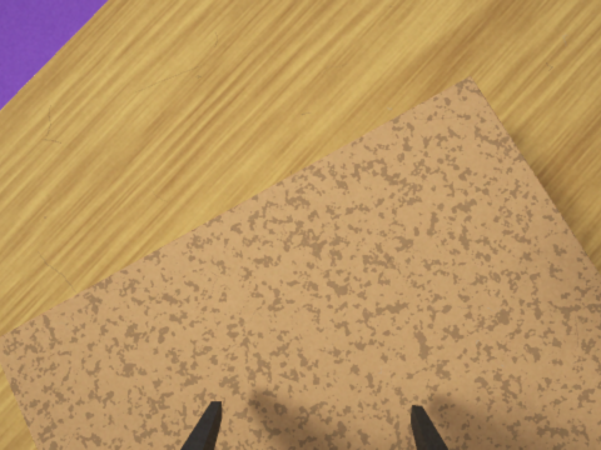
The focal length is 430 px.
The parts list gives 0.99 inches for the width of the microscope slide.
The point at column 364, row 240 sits 6.1 inches from the camera.
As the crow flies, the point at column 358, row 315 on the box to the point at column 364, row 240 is 1.1 inches.
